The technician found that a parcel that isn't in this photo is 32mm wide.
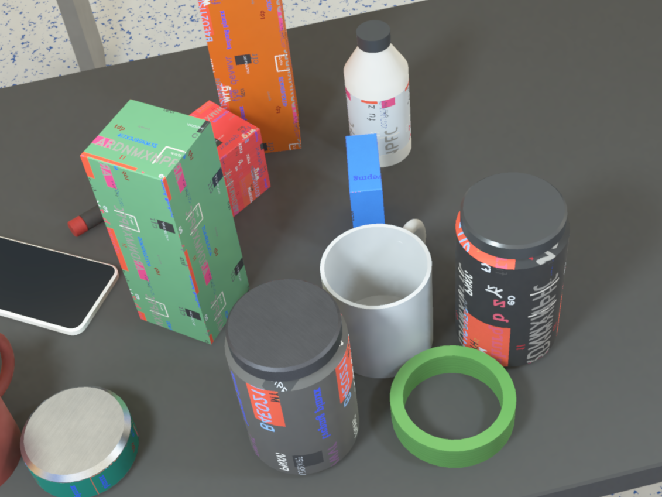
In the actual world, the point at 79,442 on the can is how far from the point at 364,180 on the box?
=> 308mm
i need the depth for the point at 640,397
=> 798mm
